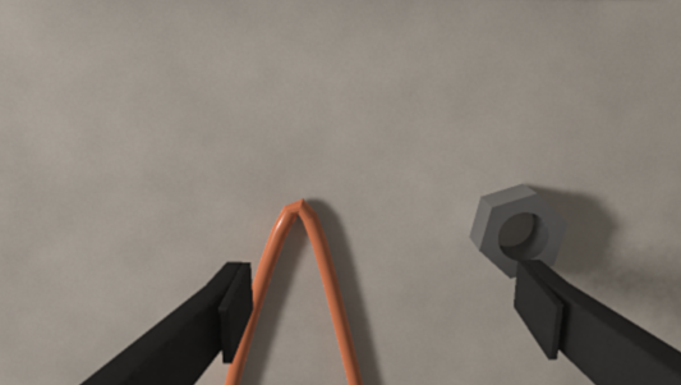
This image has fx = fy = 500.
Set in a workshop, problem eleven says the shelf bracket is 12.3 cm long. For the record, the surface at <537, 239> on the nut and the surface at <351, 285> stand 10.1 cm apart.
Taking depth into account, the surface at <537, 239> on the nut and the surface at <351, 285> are 10.1 cm apart.
